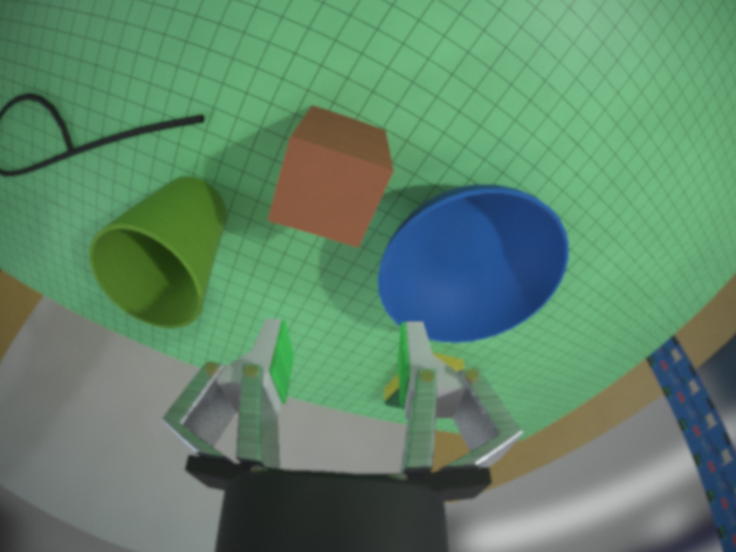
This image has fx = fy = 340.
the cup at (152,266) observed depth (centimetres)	22.2
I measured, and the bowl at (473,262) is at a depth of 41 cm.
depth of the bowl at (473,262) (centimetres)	41
